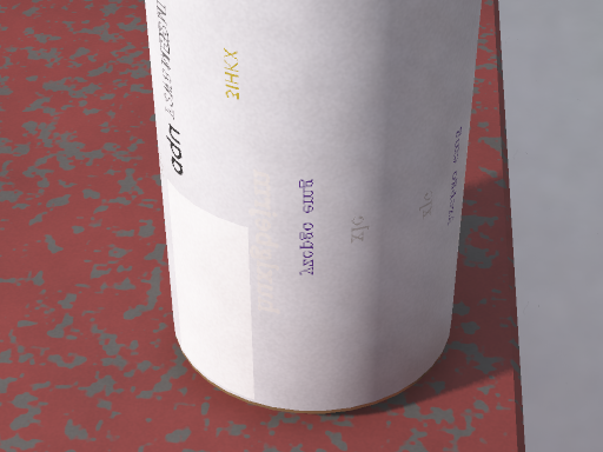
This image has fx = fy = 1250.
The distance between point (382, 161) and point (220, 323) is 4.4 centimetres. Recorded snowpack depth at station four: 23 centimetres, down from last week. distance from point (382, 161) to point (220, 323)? 4.4 centimetres
